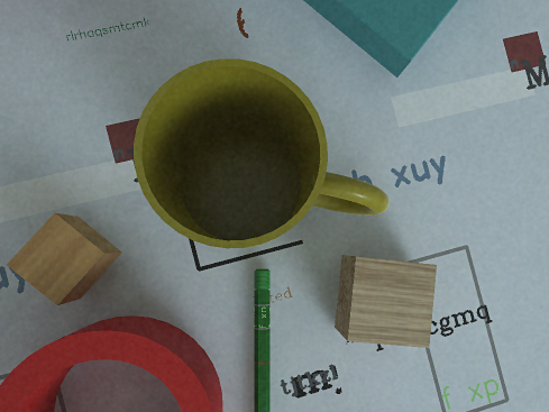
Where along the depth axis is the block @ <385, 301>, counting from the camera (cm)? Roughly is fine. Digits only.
24
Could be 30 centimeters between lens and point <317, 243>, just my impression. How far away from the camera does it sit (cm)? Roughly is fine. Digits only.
29
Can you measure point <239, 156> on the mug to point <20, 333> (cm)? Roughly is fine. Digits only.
15
